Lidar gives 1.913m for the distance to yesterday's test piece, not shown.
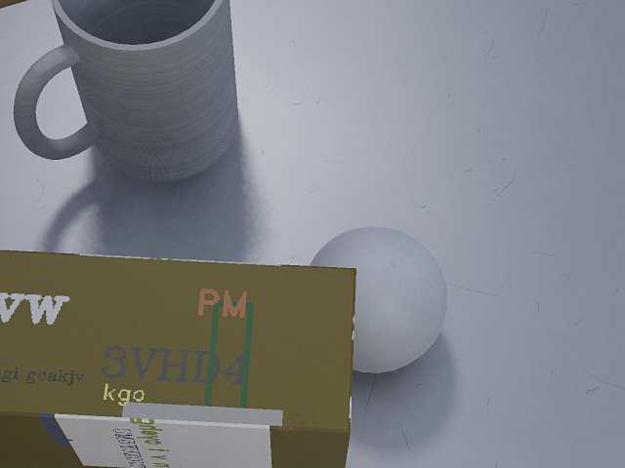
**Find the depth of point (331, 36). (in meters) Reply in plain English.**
Point (331, 36) sits 0.635m from the camera.

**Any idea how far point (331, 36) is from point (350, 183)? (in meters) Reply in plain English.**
The distance from point (331, 36) to point (350, 183) is 0.092m.

